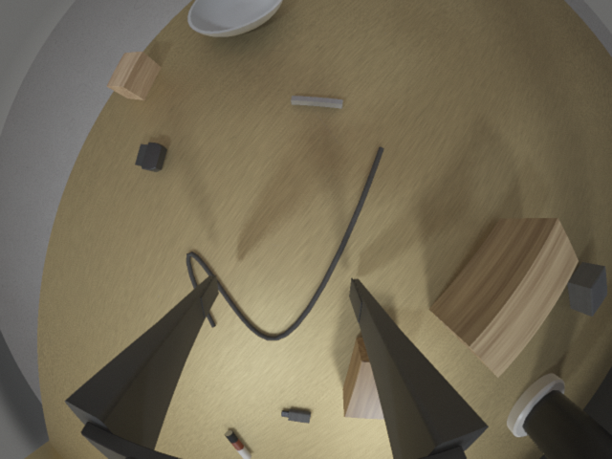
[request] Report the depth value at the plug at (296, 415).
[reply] 18.2 centimeters
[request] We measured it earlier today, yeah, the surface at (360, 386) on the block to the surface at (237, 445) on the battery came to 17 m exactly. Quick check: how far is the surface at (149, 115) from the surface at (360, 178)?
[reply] 20.9 centimeters
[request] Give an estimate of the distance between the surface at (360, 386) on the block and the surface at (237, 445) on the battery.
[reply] Roughly 16.9 centimeters. The 17 m figure must have the wrong number or unit.
